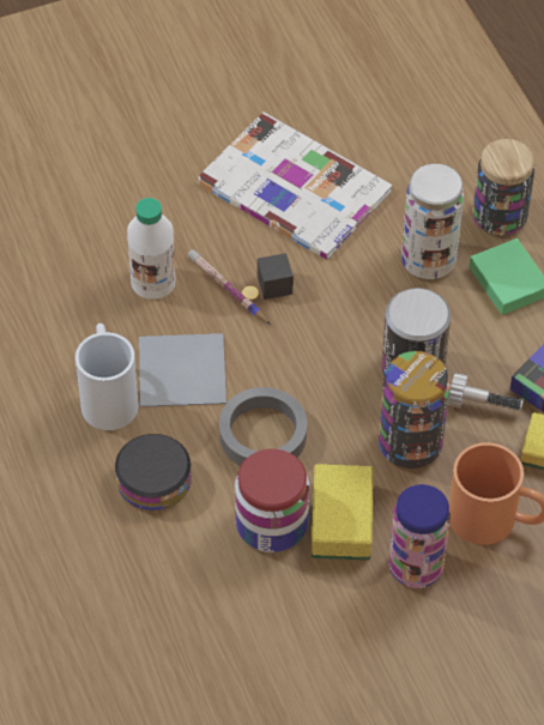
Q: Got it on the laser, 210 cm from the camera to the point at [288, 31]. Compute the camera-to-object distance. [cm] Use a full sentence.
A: The distance from the camera to the point at [288, 31] is 210 cm.
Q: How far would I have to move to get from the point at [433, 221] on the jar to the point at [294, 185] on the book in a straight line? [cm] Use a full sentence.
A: The vector from the point at [433, 221] on the jar to the point at [294, 185] on the book has a length of 17 cm.
